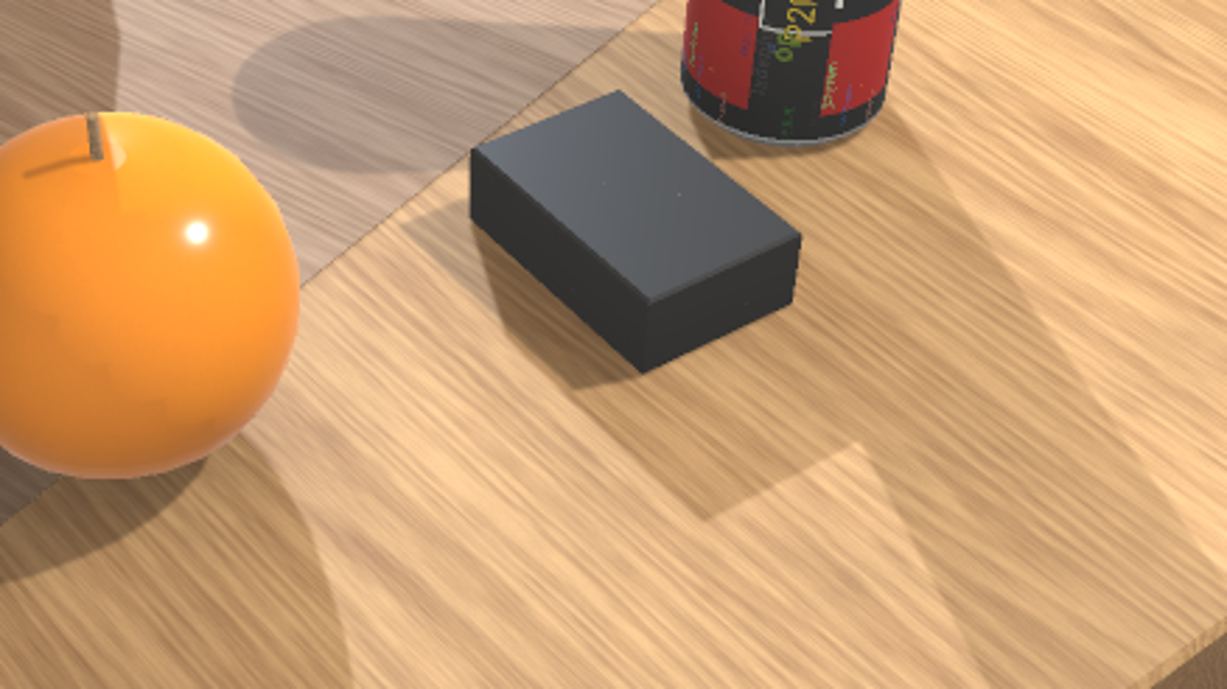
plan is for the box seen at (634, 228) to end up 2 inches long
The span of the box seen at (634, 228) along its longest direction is 2.8 inches.
